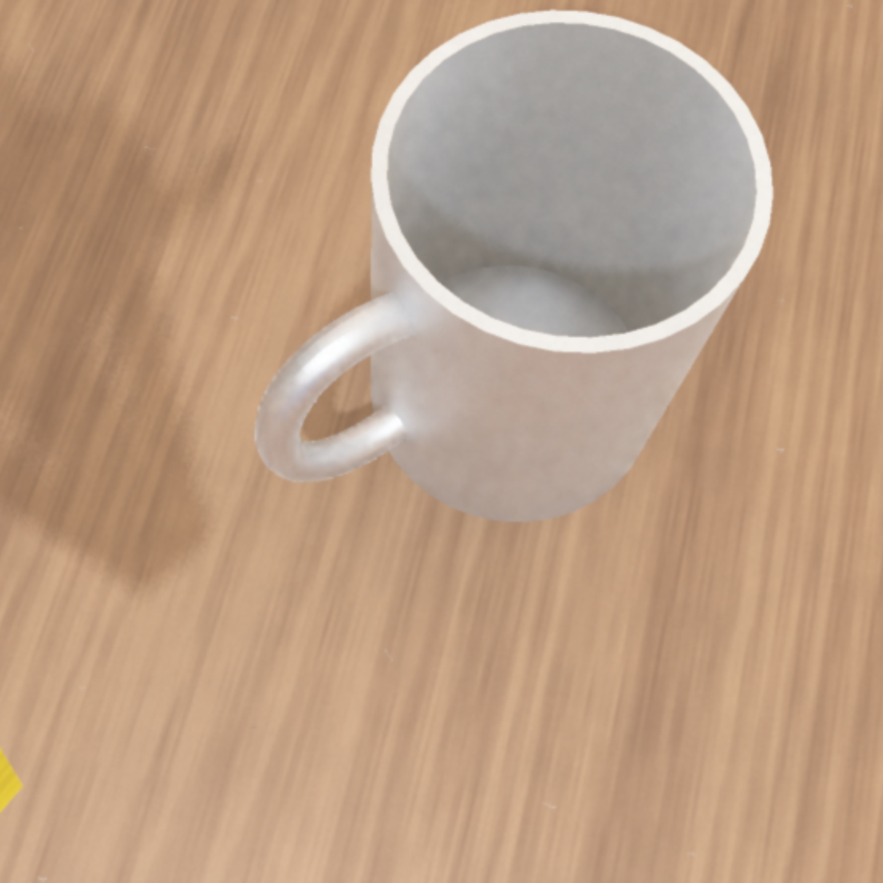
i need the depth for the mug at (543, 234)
32.3 centimetres.
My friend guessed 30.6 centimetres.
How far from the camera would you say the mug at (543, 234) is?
32.3 centimetres.
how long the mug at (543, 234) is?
12.6 centimetres.
